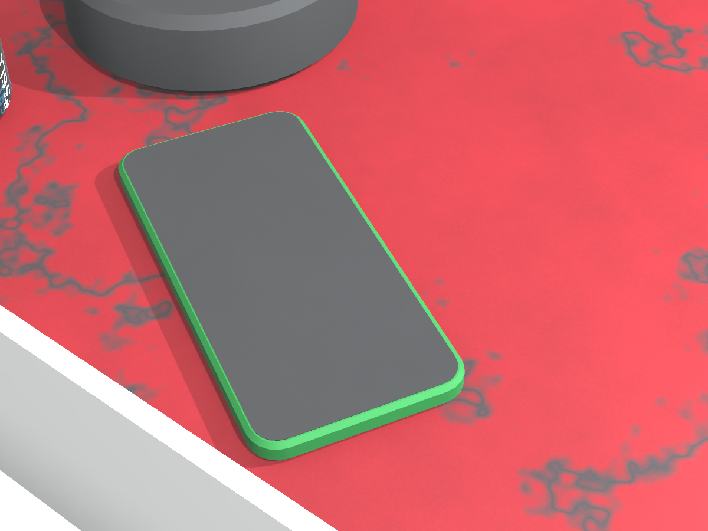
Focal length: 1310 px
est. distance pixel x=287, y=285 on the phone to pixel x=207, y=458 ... 13.5 centimetres.
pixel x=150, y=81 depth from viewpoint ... 48.8 centimetres.
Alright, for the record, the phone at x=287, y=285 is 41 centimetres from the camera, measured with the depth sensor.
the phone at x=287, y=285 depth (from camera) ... 41 centimetres.
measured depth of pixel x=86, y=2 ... 48 centimetres.
